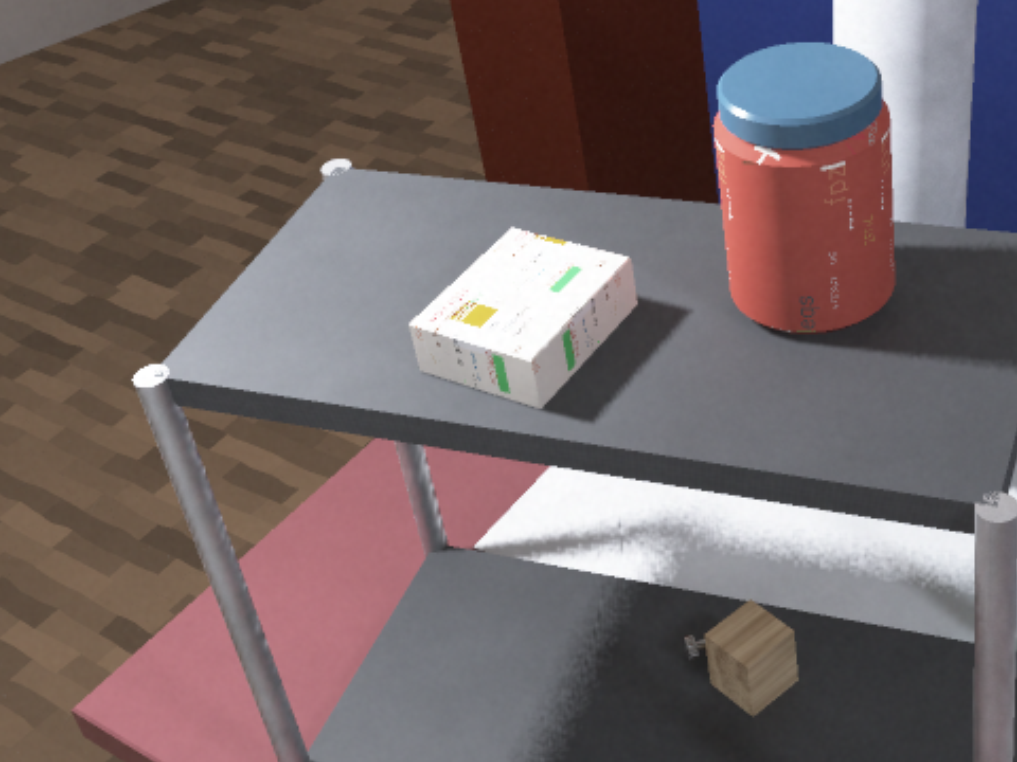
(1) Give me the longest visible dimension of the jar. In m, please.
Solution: 0.128
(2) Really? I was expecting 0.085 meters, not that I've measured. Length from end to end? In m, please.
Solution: 0.128
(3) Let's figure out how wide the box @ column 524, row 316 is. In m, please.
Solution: 0.089
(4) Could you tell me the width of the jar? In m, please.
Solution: 0.072
